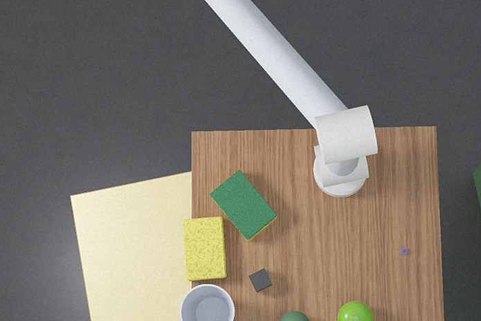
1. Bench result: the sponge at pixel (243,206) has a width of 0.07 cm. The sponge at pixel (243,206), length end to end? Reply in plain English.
Estimated 0.11 m.
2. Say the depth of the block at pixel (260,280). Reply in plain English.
Around 1.88 m.
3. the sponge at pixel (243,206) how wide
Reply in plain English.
It looks closer to 0.07 m, so I'd double-check that 0.07 cm.
